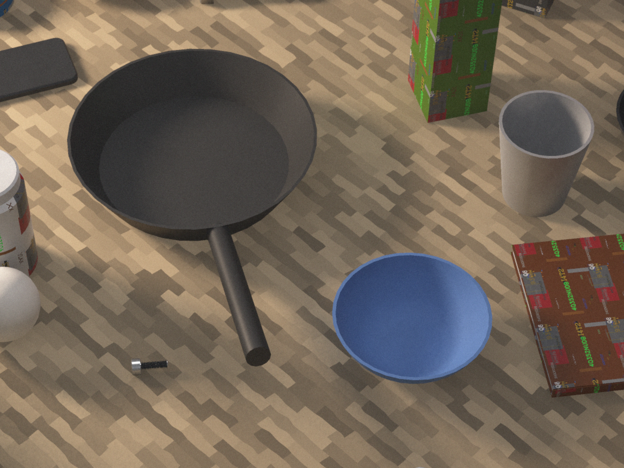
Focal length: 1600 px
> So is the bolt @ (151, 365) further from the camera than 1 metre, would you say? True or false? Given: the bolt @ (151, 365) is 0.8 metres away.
False.
